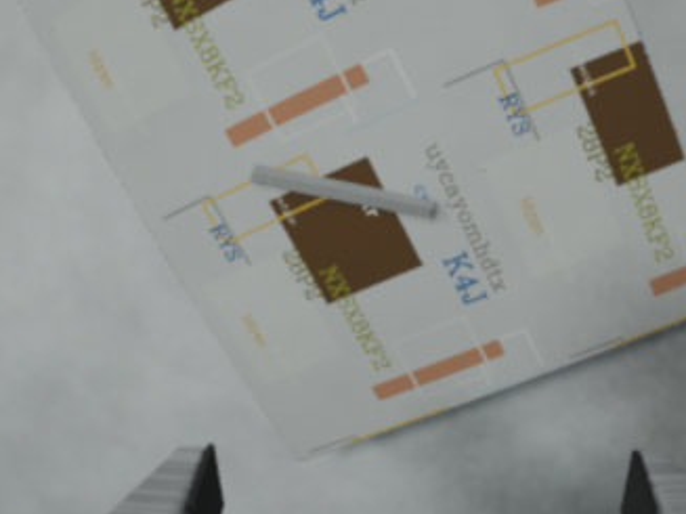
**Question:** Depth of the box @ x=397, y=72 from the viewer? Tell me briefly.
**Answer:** Estimated at 269 mm.

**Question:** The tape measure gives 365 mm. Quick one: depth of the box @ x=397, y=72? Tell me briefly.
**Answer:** From what you told me, 365 mm.

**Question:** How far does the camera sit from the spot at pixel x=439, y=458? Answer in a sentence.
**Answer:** It's 534 mm away.

